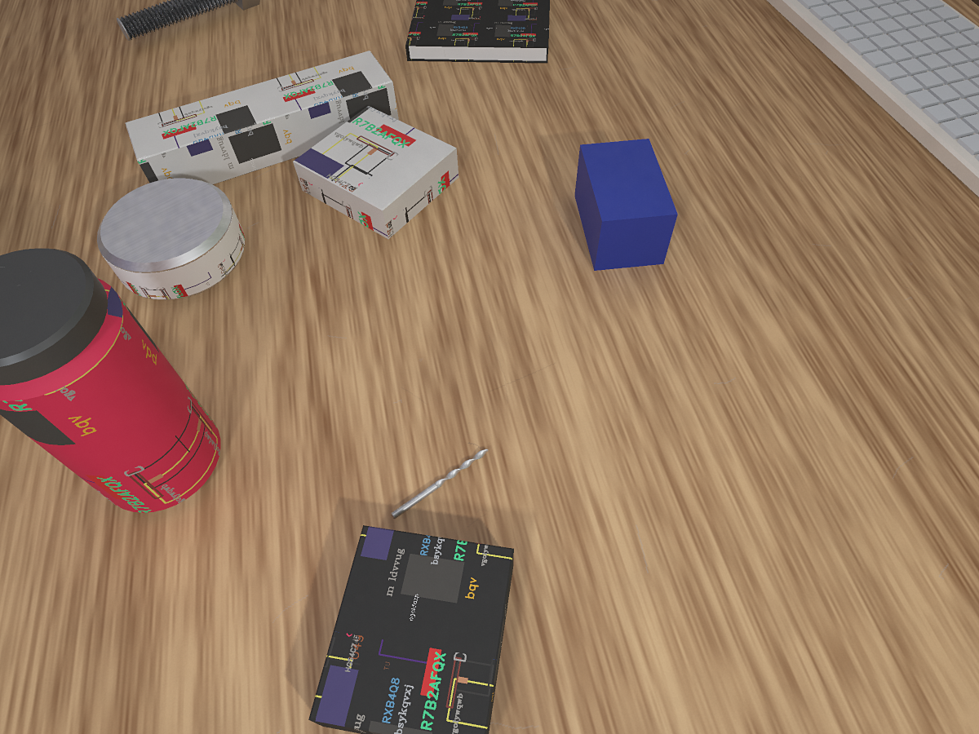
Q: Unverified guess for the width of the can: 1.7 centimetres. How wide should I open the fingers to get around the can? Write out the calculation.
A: Distance from the camera ~ 42.2 cm
Edge pixels: (112, 268), (233, 208)
Apparent span = sqrt((233 - 112)**2 + (268 - 208)**2) = 135 px
Focal length ~ 670 px
True span = distance from the camera * apparent span / focal length = 42.2 * 135 / 670 = 8.5 cm
